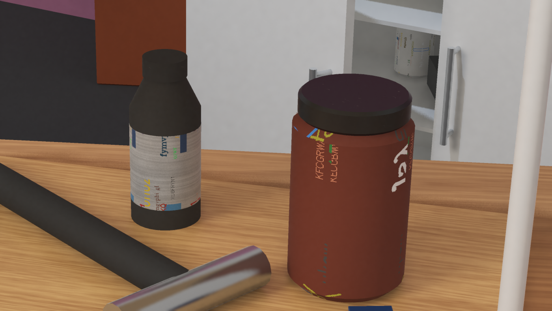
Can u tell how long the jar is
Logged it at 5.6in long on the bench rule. The true length of the jar, not its pixel size, is 5.6in.
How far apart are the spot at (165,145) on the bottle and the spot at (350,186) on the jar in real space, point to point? From the spot at (165,145) on the bottle to the spot at (350,186) on the jar it is 6.1in.
